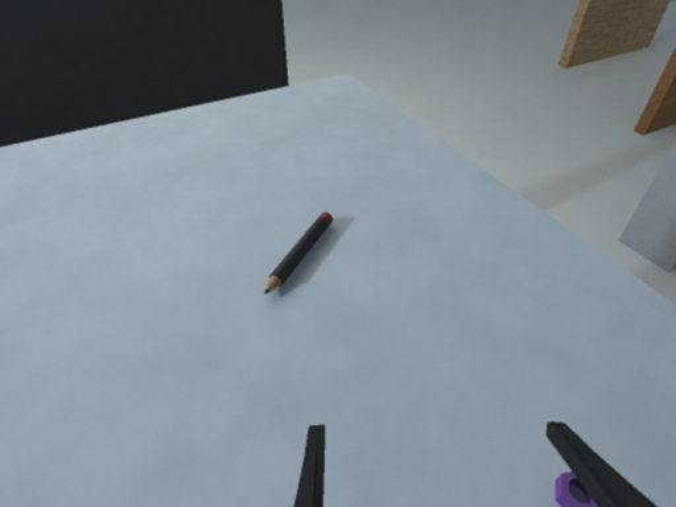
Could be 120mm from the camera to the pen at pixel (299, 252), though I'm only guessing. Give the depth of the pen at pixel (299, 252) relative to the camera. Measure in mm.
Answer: 300
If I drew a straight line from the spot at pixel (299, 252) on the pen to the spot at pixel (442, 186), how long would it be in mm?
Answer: 148
